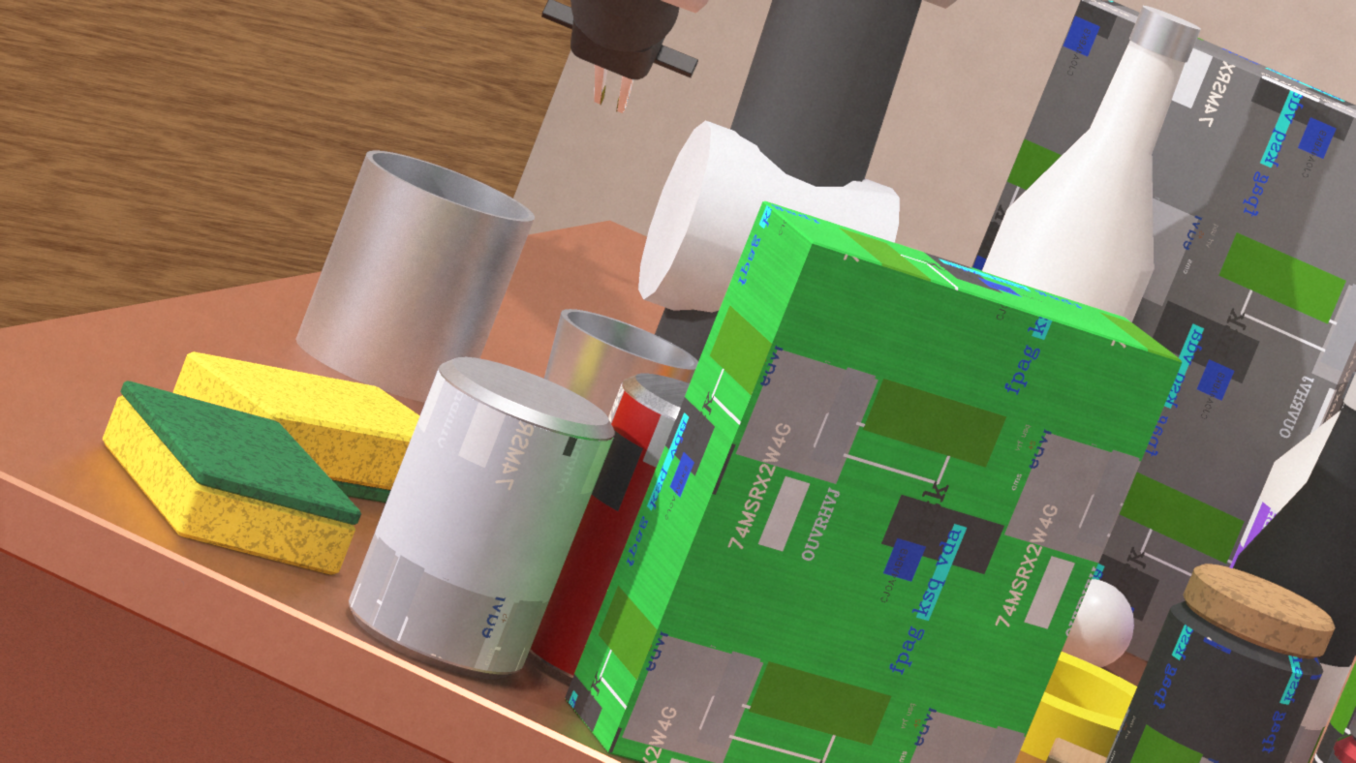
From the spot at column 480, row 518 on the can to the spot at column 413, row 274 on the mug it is 0.46m.
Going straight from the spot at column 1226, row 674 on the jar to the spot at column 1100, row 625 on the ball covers 0.42m.
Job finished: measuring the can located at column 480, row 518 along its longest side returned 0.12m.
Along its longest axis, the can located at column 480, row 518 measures 0.12m.
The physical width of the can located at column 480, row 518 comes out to 0.07m.
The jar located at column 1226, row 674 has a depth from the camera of 1.91m.
